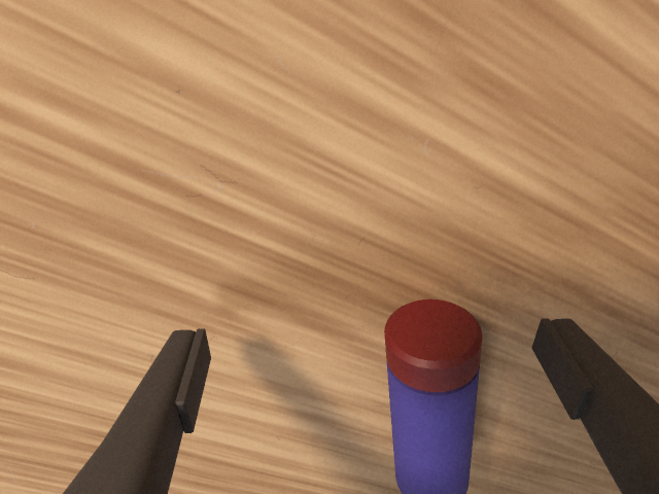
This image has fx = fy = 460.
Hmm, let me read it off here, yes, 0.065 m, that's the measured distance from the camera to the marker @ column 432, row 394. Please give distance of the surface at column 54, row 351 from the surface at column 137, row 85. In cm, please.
roughly 4.9 centimetres

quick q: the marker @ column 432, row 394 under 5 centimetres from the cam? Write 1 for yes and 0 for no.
0

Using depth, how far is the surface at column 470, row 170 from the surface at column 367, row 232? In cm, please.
roughly 1.6 centimetres

